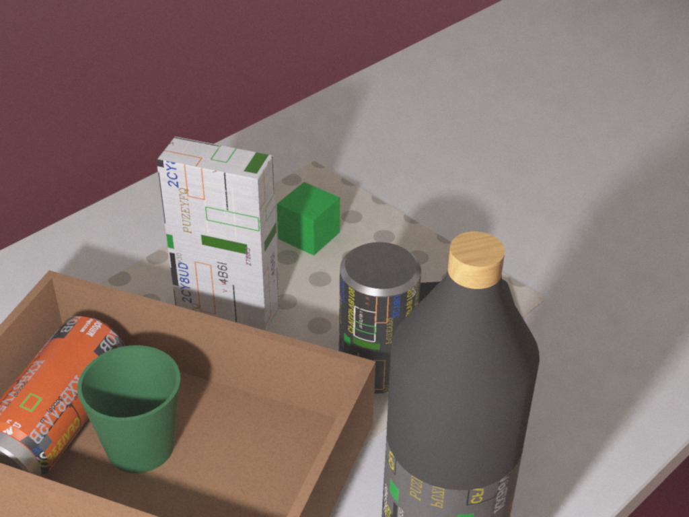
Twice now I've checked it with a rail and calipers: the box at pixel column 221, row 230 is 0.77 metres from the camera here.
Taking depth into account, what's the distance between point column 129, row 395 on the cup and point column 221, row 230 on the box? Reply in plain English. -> I get 0.135 metres.
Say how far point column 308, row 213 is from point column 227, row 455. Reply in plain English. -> Straight line: 0.235 metres.
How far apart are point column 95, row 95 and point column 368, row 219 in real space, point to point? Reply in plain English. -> Straight line: 1.626 metres.
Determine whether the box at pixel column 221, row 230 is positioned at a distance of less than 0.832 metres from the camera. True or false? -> true
